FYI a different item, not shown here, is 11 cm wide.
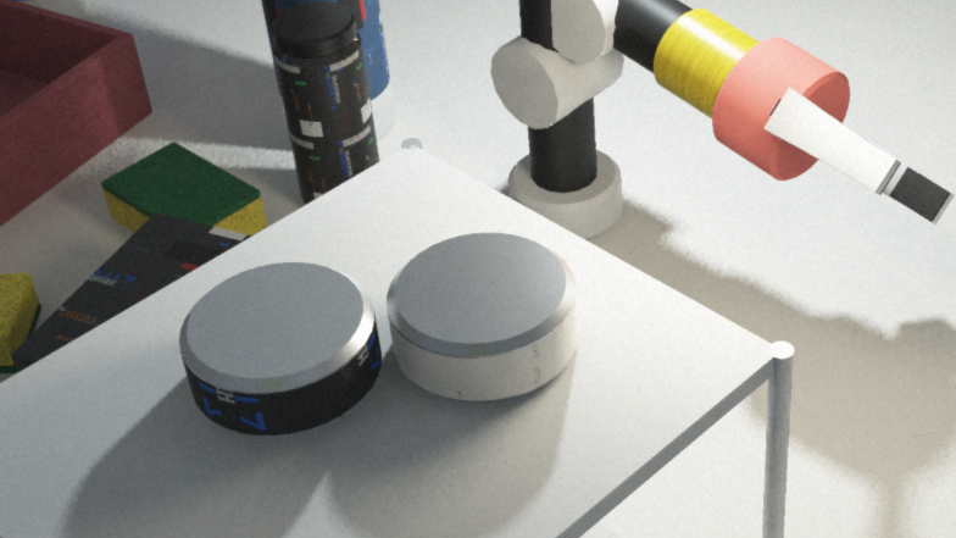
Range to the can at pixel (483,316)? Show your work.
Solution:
Physical size ≈ 8.1 cm
Opposite edges: (391, 327), (576, 306)
Apparent size = √((576 - 391)² + (327 - 306)²) = 186 px
Focal length ≈ 1550 px
Depth = focal length × physical size / apparent size = 1550 × 8.1 / 186 = 67.5 cm
